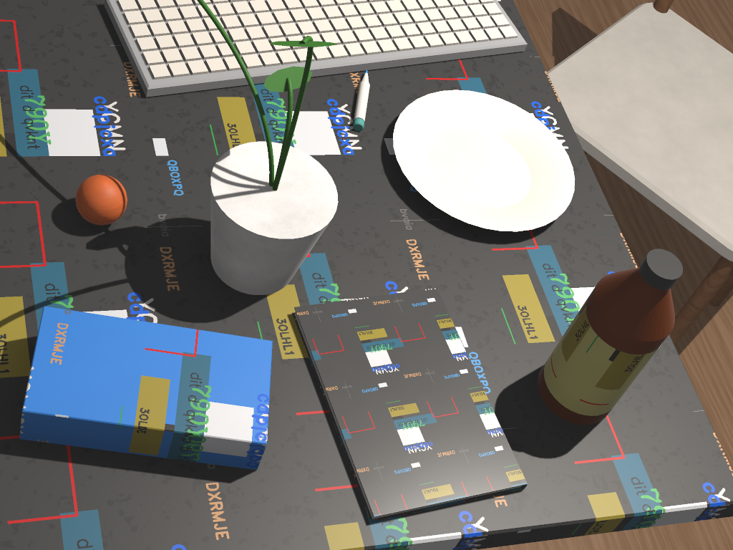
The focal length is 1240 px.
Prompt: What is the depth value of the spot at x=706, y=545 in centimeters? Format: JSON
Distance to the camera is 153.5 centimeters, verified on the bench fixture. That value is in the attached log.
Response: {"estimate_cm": 153.5}

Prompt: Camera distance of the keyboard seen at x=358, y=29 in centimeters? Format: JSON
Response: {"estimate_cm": 96.2}

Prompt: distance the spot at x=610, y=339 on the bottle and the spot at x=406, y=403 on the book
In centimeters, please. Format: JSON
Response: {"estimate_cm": 12.9}

